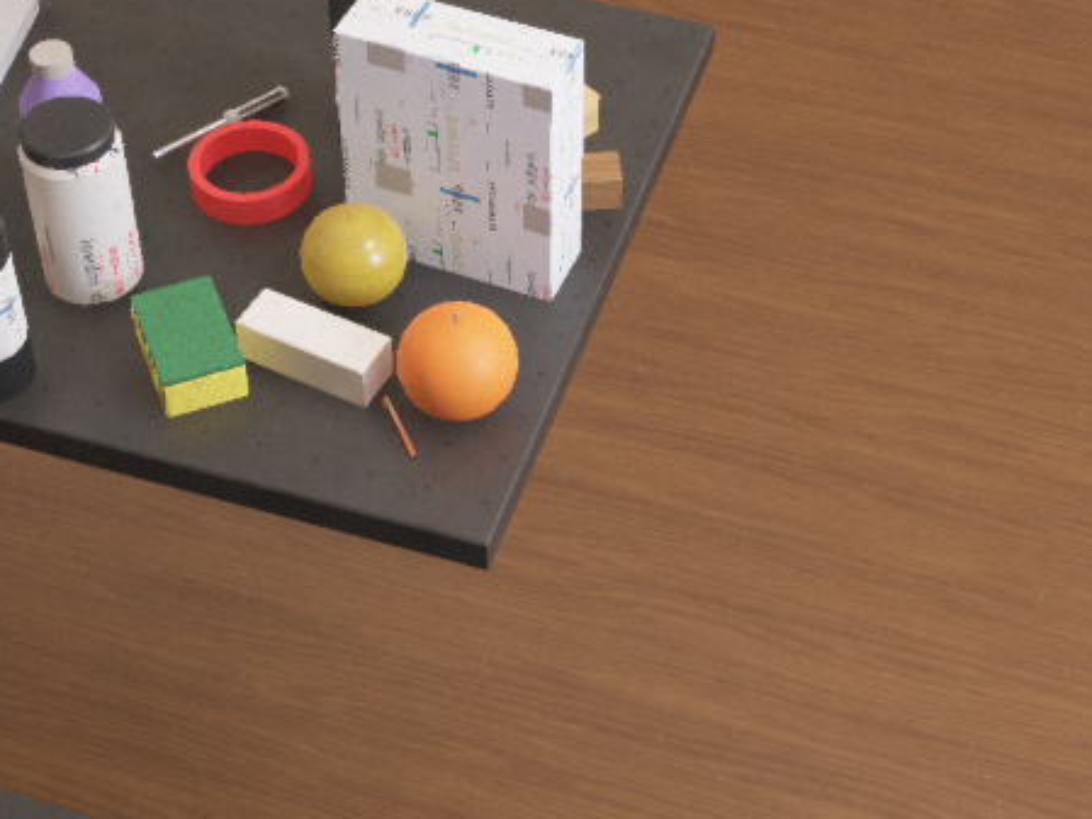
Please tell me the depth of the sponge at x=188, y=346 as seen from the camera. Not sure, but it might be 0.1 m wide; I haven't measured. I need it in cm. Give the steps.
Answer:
True size ≈ 6.2 cm
Opposite edges: (147, 359), (232, 331)
Apparent size = √((232 − 147)² + (359 − 331)²) = 89 px
Focal length ≈ 2250 px
Distance from the camera = focal length × true size ÷ apparent size = 2250 × 6.2 ÷ 89 = 156.7 cm
